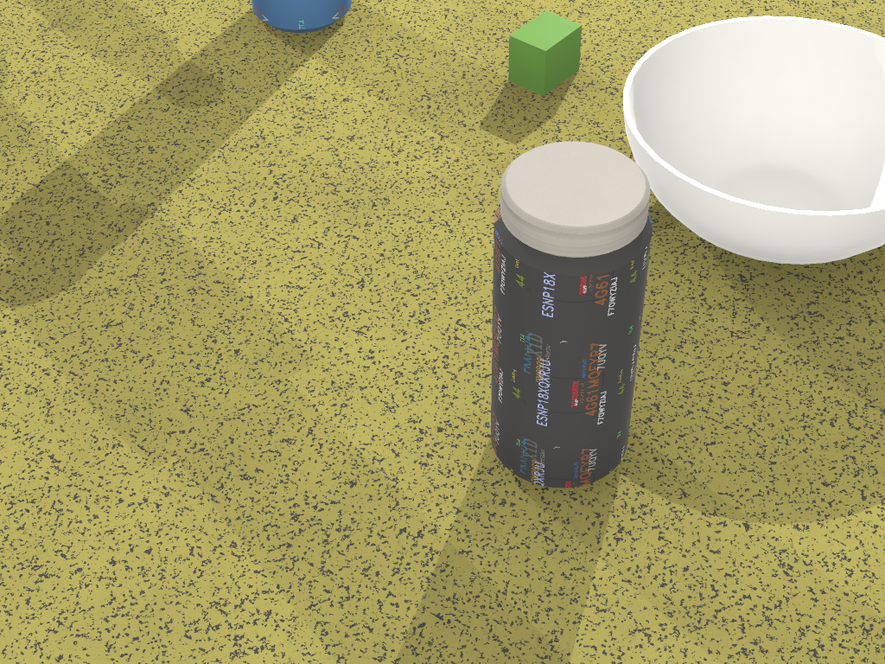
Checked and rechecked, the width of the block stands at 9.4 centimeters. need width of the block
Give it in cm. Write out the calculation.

Physical size ≈ 9.4 cm, as given
Answer: 9.4 cm
